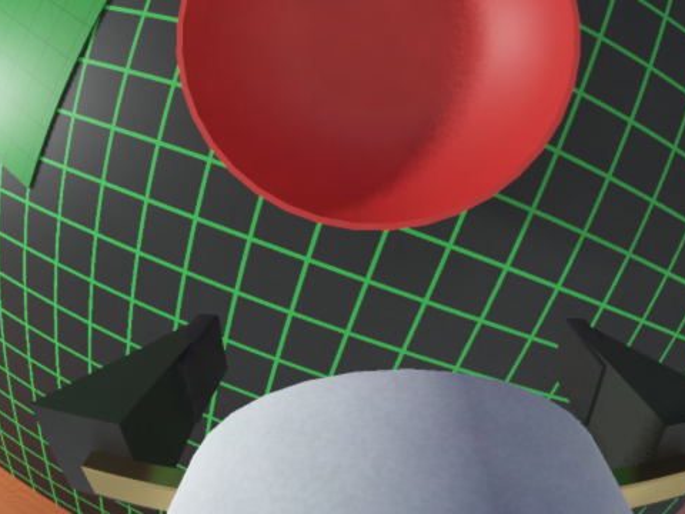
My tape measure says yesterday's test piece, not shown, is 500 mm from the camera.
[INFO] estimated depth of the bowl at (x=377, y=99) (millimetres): 216
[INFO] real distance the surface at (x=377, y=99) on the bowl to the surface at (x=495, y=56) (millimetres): 66
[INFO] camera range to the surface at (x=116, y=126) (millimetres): 242
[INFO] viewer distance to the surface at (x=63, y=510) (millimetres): 394
